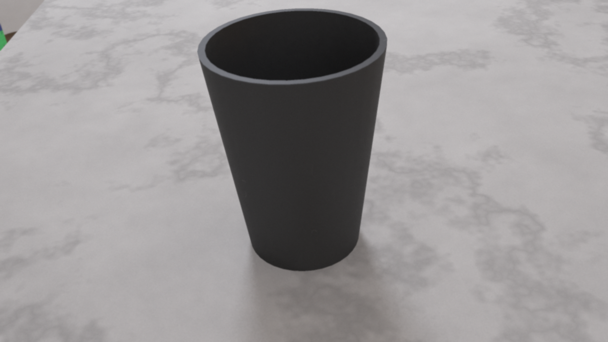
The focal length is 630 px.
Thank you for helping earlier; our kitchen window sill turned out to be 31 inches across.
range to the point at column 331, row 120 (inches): 9.3
